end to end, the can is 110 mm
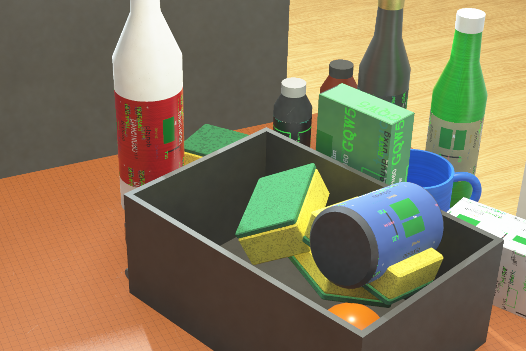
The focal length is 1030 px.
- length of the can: 110 mm
